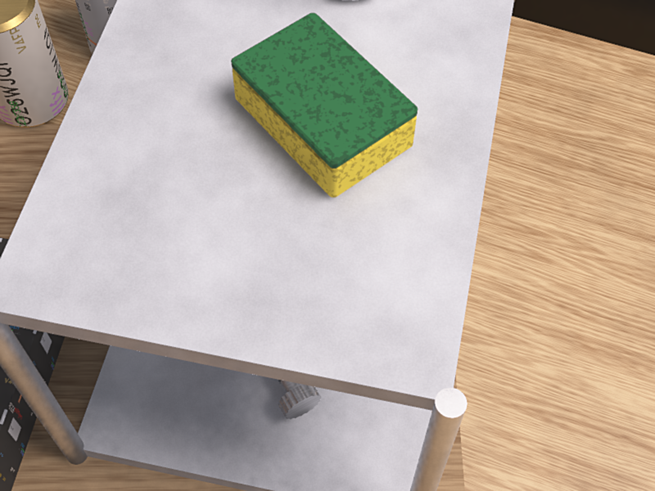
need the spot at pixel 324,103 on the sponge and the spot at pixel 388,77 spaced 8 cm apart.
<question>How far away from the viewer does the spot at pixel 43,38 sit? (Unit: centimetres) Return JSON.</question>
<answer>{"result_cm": 76.6}</answer>
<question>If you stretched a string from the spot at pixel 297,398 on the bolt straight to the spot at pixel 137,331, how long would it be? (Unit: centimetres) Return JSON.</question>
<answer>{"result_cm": 20.4}</answer>
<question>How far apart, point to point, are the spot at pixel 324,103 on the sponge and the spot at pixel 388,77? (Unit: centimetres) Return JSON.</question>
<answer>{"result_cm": 7}</answer>
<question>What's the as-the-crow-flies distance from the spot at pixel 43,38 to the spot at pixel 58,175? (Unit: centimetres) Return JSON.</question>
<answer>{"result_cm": 28.7}</answer>
